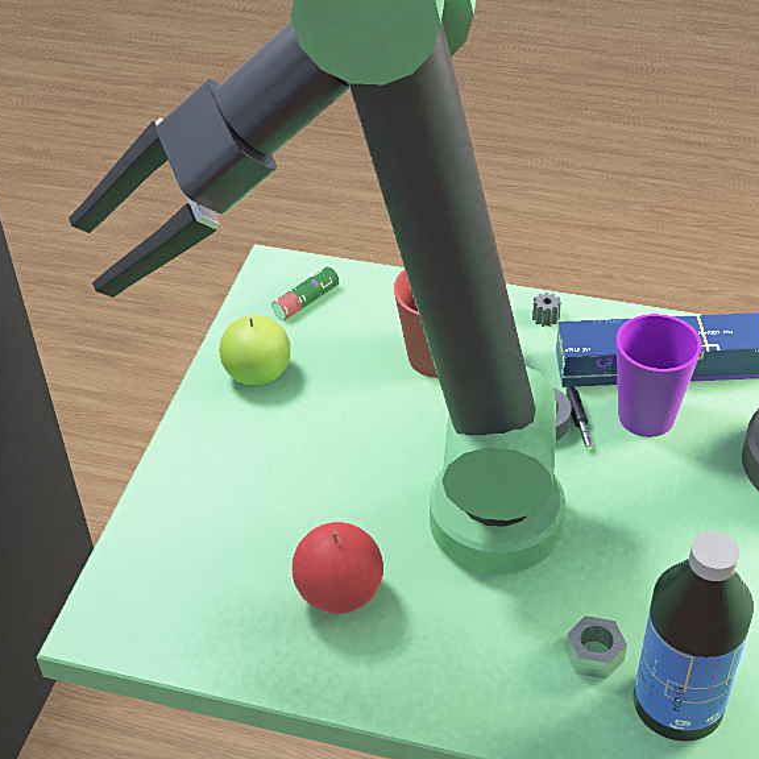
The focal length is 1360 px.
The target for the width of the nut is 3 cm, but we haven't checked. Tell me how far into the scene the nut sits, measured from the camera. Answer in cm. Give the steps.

True span: about 4.4 cm
Edges: (565, 642), (625, 652)
Apparent span = sqrt((625 - 565)^2 + (652 - 642)^2) = 61 px
Depth = focal length * true span / apparent span = 1360 * 4.4 / 61 = 98.1 cm
